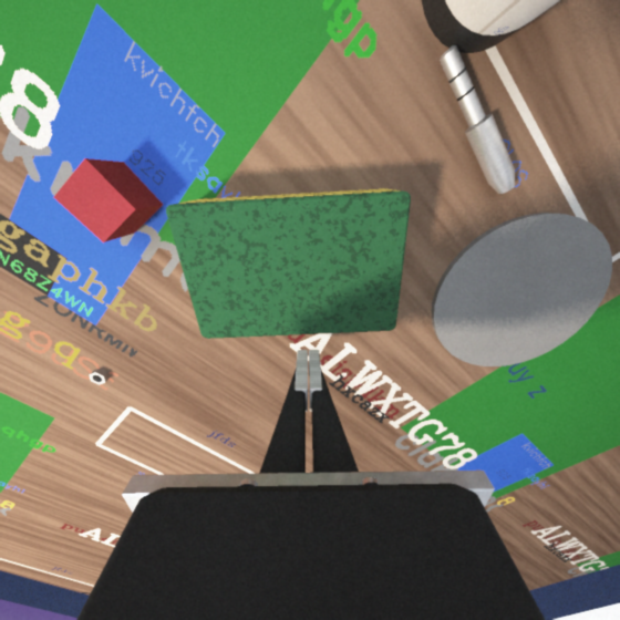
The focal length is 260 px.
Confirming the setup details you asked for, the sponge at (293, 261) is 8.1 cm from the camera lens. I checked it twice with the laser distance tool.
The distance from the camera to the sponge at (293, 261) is 8.1 cm.
